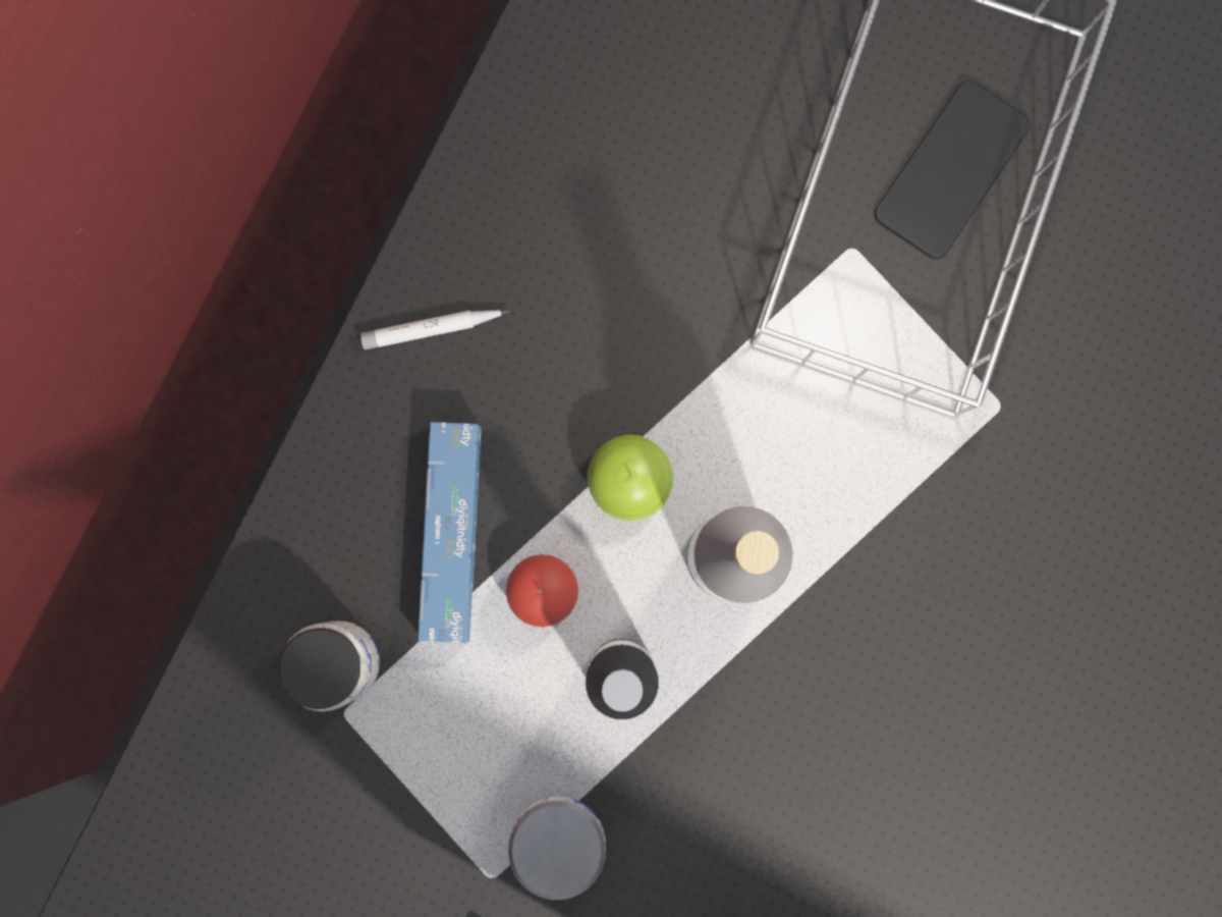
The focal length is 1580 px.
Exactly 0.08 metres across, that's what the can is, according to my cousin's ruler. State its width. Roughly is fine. 0.08 metres
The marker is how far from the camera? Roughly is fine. roughly 1.36 metres
